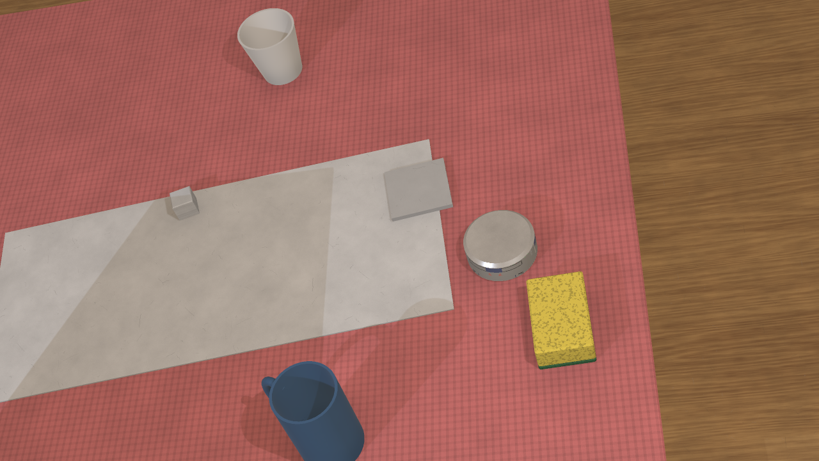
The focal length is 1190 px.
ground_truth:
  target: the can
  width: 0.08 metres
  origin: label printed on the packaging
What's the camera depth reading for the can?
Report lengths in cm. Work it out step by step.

True span ≈ 8.0 cm, as given
Opposite edges: (466, 254), (535, 236)
Span in pixels = √((535 - 466)² + (254 - 236)²) = 71 px
Distance from the camera = focal length × true span / span in pixels = 1190 × 8.0 / 71 = 134.1 cm
